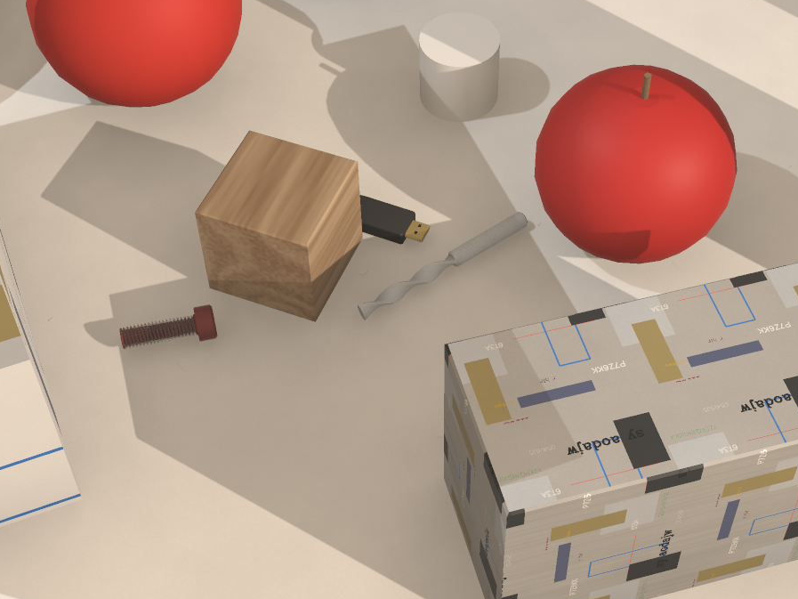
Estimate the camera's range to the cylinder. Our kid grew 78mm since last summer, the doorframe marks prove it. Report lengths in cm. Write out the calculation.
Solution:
Physical span ≈ 3.1 cm
Opposite edges: (420, 67), (498, 67)
Span in pixels = 498 − 420 = 78 px
Focal length ≈ 1460 px
Depth = focal length × physical span / span in pixels = 1460 × 3.1 / 78 = 58.0 cm
